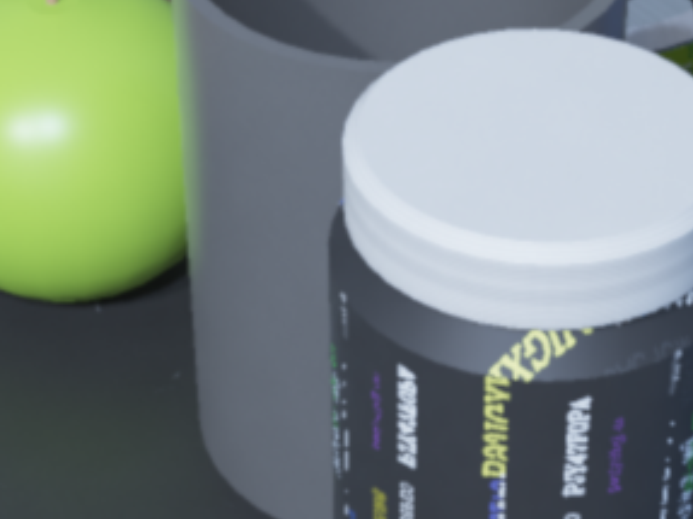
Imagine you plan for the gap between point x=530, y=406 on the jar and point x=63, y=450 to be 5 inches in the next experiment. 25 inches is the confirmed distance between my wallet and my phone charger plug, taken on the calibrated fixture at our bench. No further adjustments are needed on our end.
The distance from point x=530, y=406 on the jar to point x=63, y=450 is 6 inches.
